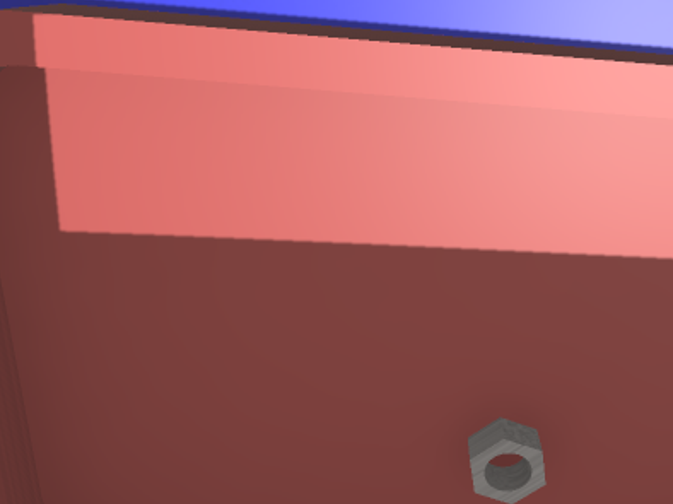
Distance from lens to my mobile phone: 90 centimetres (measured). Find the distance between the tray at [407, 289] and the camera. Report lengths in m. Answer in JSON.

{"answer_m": 0.117}

